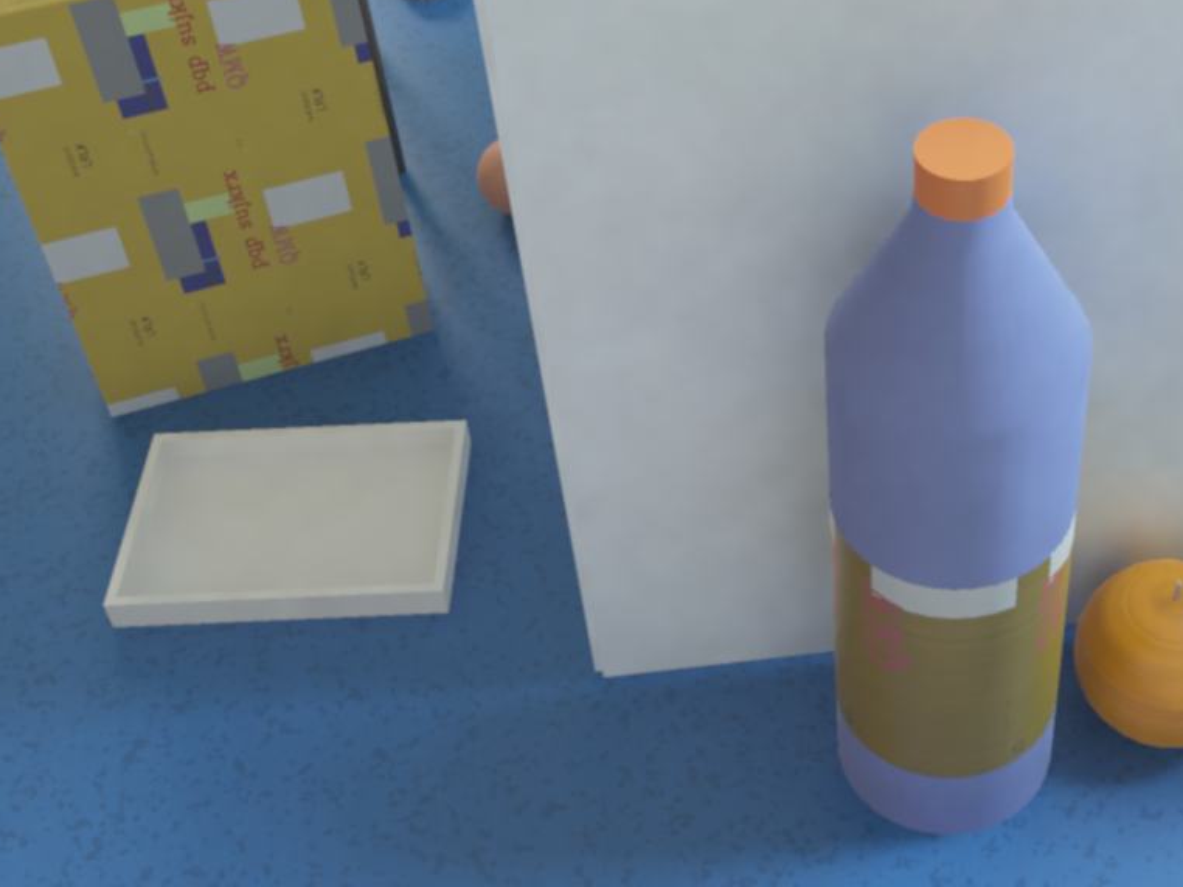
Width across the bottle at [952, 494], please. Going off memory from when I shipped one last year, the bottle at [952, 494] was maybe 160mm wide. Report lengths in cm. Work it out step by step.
Distance from the camera ≈ 63.6 cm
Opposite edges: (829, 476), (1078, 476)
Size in pixels = 1078 - 829 = 249 px
Focal length ≈ 1890 px
Actual size = distance from the camera * size in pixels / focal length = 63.6 * 249 / 1890 = 8.4 cm
